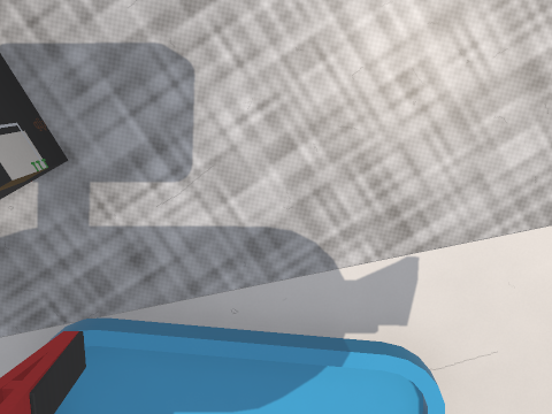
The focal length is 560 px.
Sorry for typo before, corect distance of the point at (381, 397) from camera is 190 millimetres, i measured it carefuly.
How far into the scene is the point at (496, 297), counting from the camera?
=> 184 millimetres
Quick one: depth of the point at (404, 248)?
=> 182 millimetres
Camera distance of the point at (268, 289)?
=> 185 millimetres
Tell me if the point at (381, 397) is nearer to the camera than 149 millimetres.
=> no
